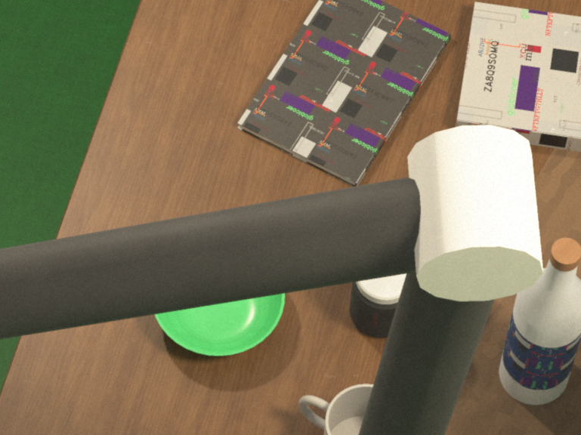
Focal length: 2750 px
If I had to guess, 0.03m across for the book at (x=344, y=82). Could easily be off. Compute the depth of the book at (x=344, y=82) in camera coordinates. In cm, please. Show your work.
Real size ≈ 15.8 cm
Edges: (289, 46), (400, 116)
Size in the image = √((400 − 289)² + (116 − 46)²) = 131 px
Depth = focal length × real size ÷ size in the image = 2750 × 15.8 ÷ 131 = 331.7 cm
